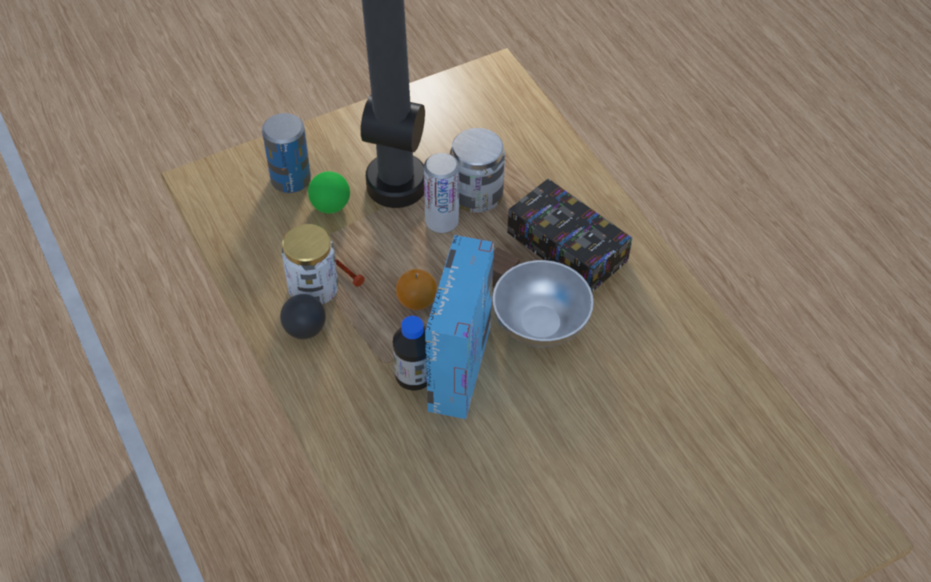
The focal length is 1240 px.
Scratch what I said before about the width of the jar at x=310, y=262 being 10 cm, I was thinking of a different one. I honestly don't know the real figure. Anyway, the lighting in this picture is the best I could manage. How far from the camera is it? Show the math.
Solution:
Actual span ≈ 7.3 cm
Edge pixels: (284, 268), (335, 261)
Apparent span = √((335 - 284)² + (268 - 261)²) = 51 px
Distance = focal length × actual span / apparent span = 1240 × 7.3 / 51 = 177.5 cm
